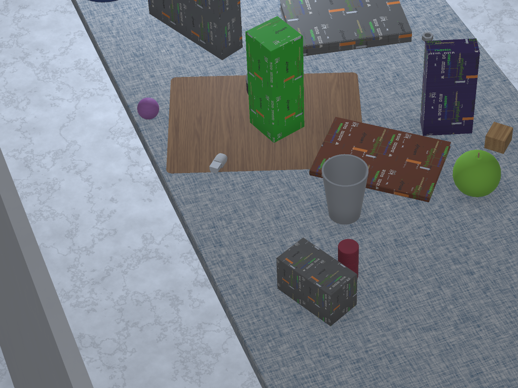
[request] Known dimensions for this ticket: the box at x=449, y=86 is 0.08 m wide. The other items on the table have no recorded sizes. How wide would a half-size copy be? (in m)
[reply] 0.04 m
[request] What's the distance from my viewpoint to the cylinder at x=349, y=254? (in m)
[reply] 1.87 m
